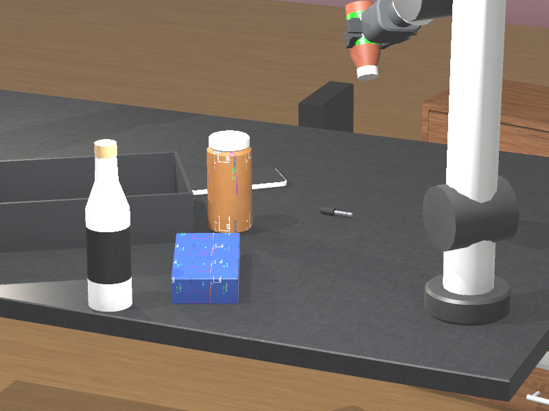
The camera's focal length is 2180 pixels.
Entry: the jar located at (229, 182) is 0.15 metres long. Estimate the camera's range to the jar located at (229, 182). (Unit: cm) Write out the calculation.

True size ≈ 15.0 cm (as stated)
Endpoints: (229, 131), (229, 232)
Size in the image = 232 − 131 = 101 px
Depth = focal length × true size ÷ size in the image = 2180 × 15.0 ÷ 101 = 323.8 cm
